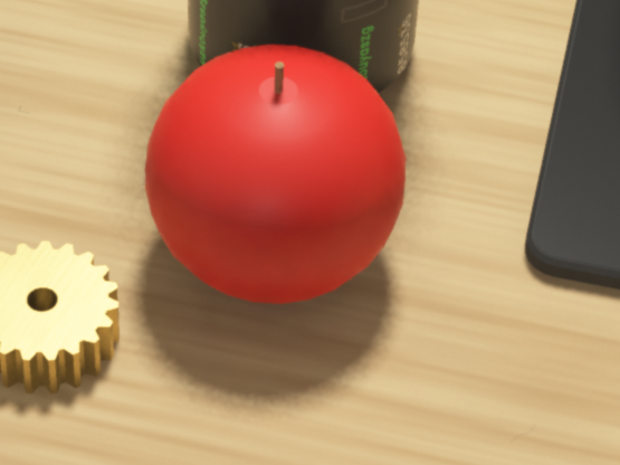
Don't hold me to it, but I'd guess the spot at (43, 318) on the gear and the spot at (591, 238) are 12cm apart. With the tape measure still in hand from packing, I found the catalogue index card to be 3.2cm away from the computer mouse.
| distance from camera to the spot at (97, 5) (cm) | 79.5 |
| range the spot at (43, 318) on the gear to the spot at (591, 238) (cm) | 16.5 |
